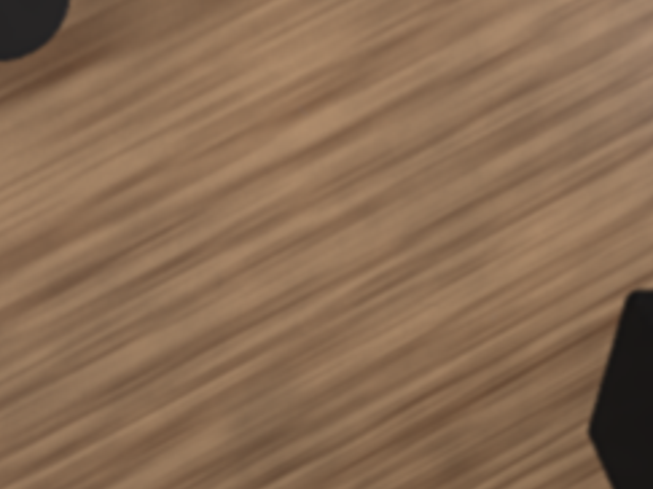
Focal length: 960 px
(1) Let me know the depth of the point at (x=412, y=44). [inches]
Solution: 10.8
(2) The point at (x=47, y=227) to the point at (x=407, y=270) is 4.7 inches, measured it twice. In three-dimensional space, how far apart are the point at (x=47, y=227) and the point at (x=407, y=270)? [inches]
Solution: 4.7
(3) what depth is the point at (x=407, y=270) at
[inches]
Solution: 12.6
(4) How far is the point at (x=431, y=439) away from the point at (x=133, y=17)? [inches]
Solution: 7.8
